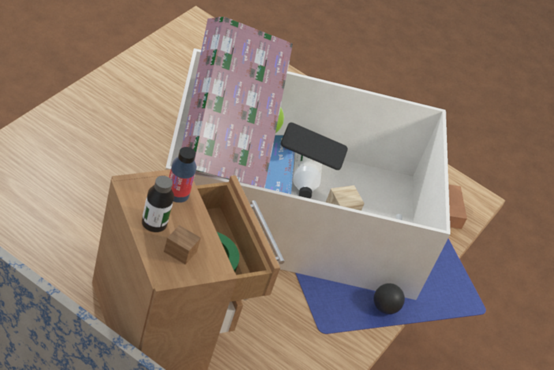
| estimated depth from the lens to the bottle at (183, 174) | 197 cm |
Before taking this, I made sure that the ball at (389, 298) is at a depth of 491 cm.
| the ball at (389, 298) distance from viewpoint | 491 cm |
